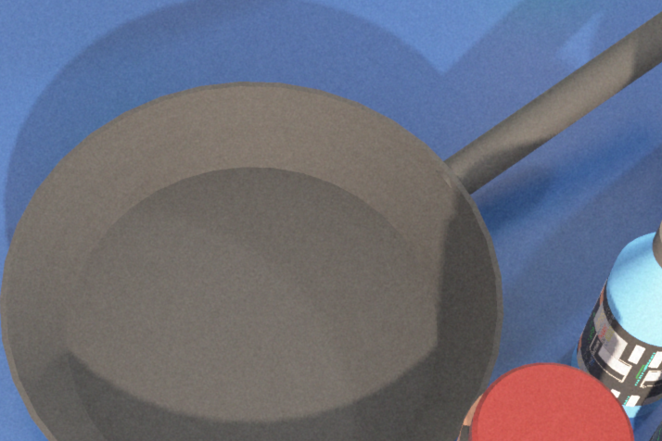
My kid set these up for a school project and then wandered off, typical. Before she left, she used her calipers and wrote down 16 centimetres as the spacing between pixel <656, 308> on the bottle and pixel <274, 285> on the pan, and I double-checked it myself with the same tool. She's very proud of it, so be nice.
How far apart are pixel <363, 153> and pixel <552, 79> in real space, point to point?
10.3 centimetres

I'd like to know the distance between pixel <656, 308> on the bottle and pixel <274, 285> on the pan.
16 centimetres

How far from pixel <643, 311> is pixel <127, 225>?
21.5 centimetres

